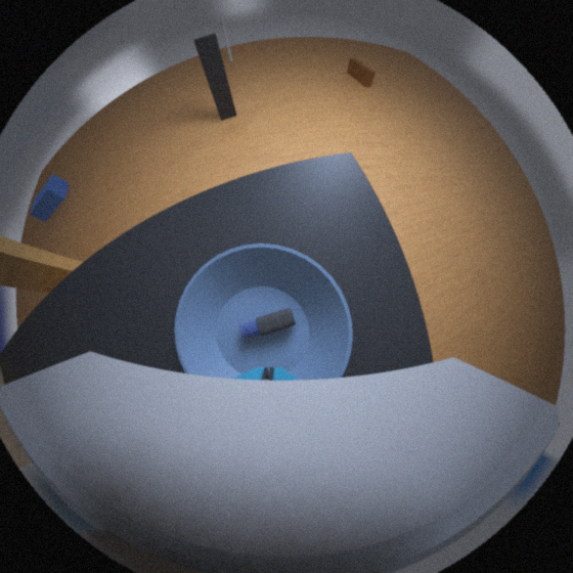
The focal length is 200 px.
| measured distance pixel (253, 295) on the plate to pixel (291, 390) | 13cm |
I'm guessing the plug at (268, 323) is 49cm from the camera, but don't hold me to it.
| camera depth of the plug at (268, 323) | 16cm |
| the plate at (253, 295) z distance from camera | 17cm |
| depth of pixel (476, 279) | 102cm |
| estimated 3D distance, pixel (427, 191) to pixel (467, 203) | 48cm |
